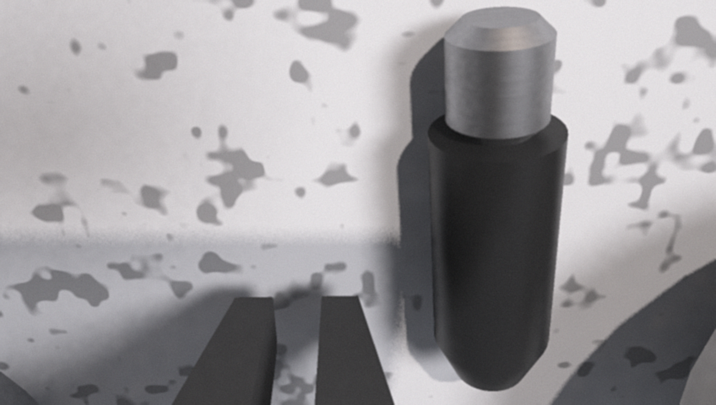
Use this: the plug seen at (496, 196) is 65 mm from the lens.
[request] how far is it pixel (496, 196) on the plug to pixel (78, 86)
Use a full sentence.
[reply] Between pixel (496, 196) on the plug and pixel (78, 86), the distance is 49 mm.
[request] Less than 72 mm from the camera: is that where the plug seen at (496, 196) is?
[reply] Yes
